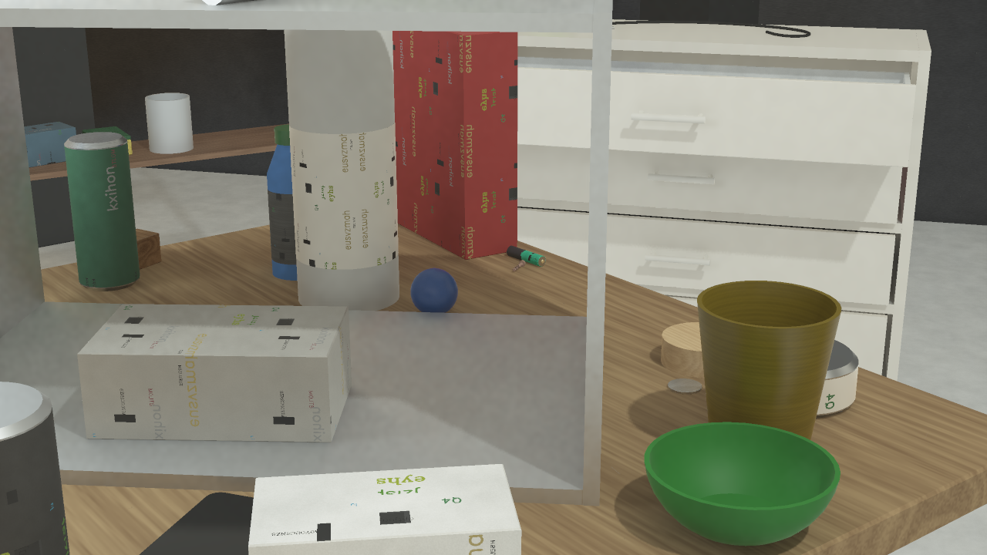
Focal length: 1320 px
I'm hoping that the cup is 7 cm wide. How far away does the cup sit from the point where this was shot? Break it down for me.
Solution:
True size ≈ 7.9 cm
Endpoints: (701, 344), (827, 366)
Apparent size = √((827 - 701)² + (366 - 344)²) = 128 px
Distance = focal length · true size / apparent size = 1320 · 7.9 / 128 = 81.5 cm
